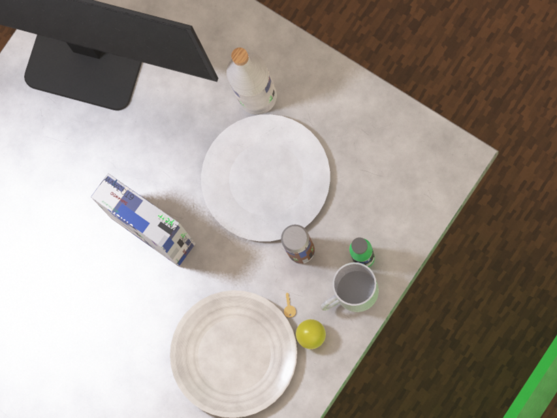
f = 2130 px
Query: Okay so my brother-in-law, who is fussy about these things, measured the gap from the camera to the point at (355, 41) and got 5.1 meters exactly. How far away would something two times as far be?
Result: 10.2 meters
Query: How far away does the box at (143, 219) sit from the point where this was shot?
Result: 3.94 meters
